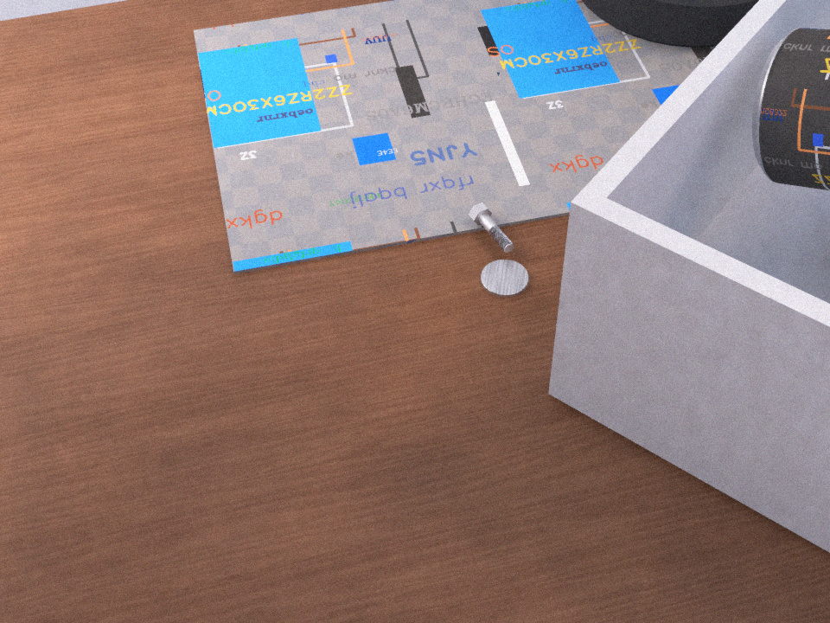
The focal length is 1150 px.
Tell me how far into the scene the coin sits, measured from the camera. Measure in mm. 562 mm
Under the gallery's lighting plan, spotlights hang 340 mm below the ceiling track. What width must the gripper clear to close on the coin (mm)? 23 mm
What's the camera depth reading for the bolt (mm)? 576 mm
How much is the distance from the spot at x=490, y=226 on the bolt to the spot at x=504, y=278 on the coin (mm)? 30 mm
